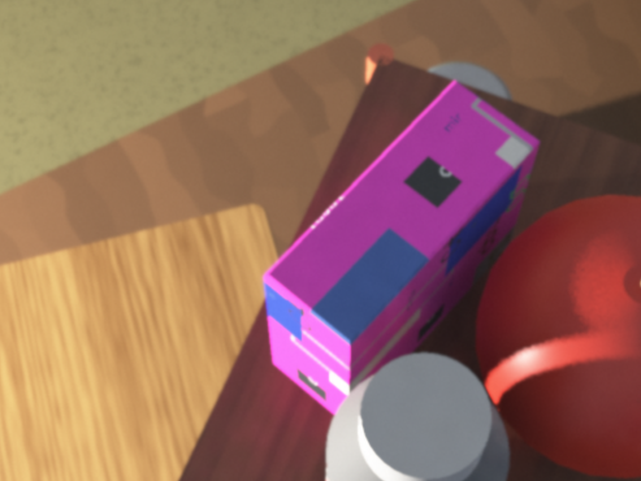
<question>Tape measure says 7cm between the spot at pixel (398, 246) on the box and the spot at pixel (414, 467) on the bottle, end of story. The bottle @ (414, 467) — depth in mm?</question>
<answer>284</answer>
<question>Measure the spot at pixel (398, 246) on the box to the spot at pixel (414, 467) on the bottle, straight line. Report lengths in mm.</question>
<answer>70</answer>
